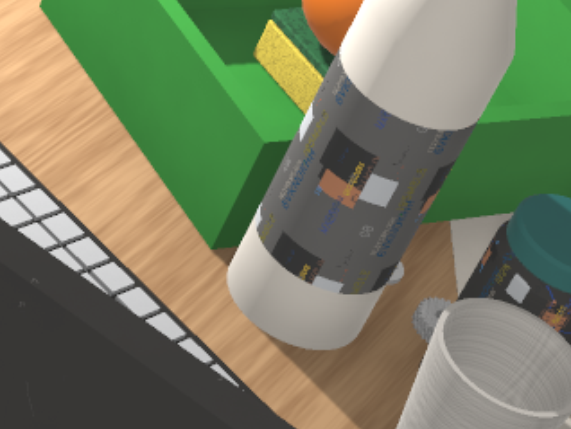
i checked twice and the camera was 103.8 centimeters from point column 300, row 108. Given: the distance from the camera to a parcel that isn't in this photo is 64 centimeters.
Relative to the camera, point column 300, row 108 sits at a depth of 103.8 centimeters.
